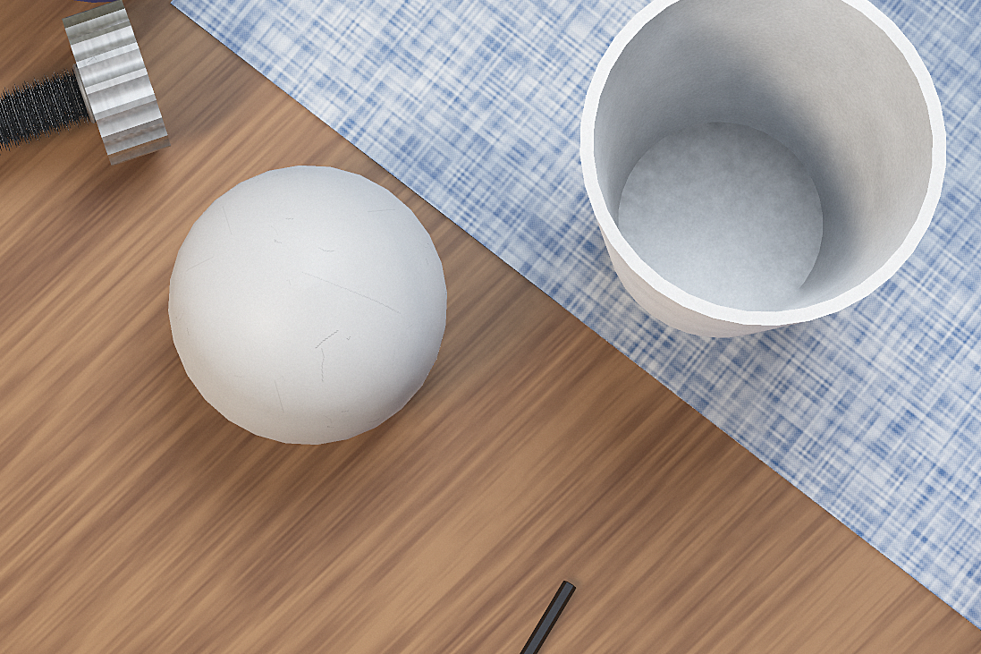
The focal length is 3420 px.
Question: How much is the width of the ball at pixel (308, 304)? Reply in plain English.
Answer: The ball at pixel (308, 304) measures 65 millimeters across.

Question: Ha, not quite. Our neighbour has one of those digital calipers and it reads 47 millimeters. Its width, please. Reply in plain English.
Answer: Edge to edge, the ball at pixel (308, 304) spans 47 millimeters.

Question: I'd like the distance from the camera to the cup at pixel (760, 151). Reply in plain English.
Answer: Measured from the camera, the cup at pixel (760, 151) is 616 millimeters away.

